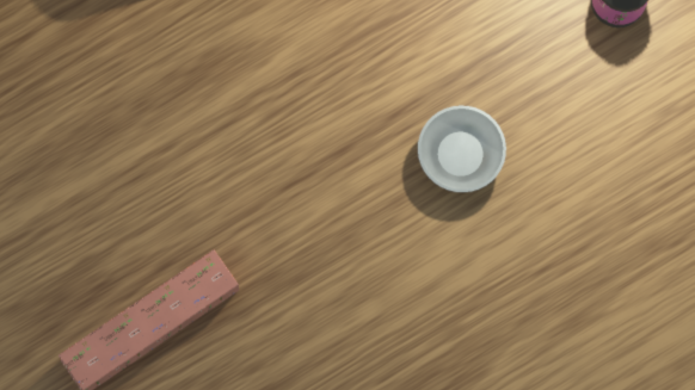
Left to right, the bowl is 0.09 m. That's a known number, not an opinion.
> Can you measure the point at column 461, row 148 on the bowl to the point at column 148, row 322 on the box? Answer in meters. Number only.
0.38
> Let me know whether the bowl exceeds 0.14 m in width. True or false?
false
